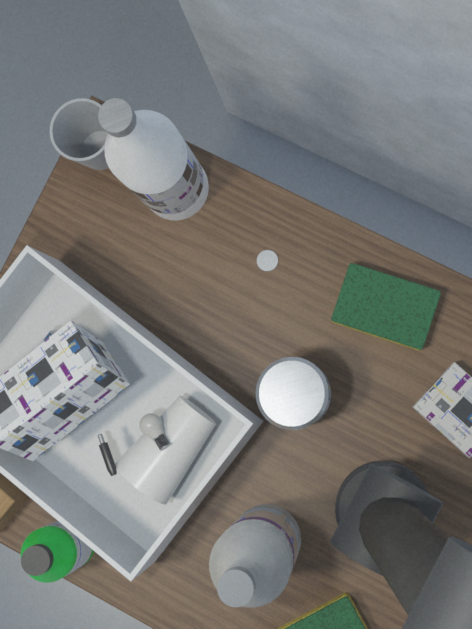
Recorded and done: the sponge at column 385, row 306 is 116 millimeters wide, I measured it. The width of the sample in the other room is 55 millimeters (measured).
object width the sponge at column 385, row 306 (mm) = 116
